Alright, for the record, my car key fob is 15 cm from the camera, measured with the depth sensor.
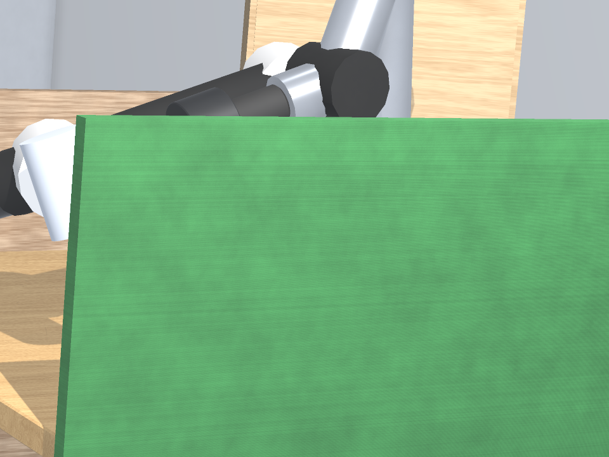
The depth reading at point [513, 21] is 296 cm.
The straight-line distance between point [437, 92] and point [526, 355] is 66 cm.
